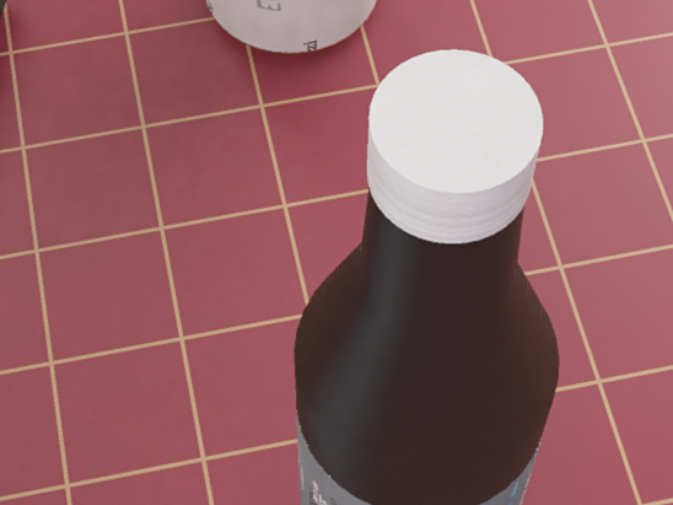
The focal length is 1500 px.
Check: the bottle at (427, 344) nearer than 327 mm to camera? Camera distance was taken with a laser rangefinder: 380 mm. no
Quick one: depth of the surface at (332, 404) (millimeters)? around 412 mm
